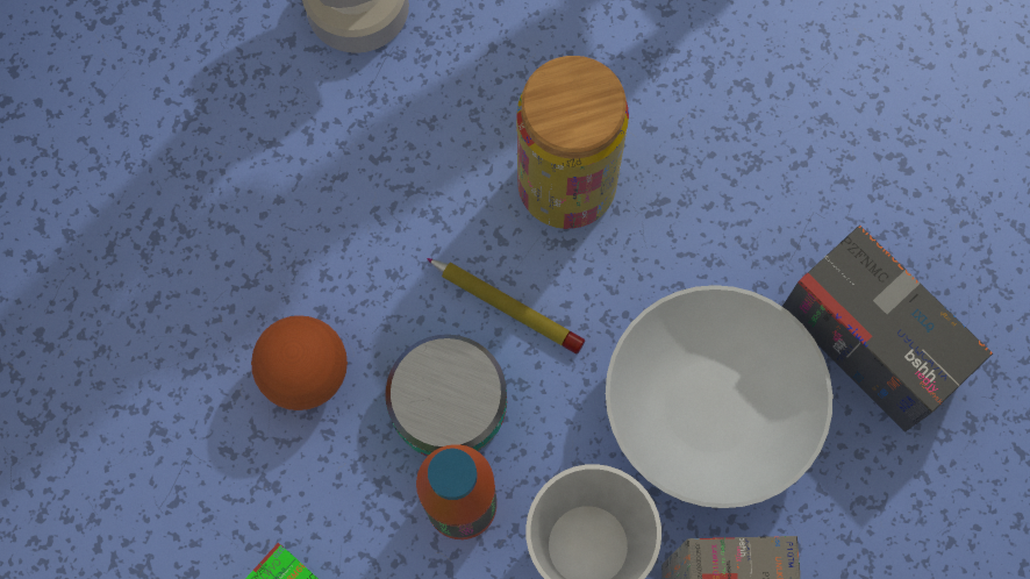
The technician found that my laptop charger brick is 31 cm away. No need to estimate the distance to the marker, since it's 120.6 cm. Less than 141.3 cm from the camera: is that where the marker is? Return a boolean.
True
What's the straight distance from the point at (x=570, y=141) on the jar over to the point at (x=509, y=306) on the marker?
Approximately 18.9 cm.
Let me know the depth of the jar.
Approximately 107.2 cm.
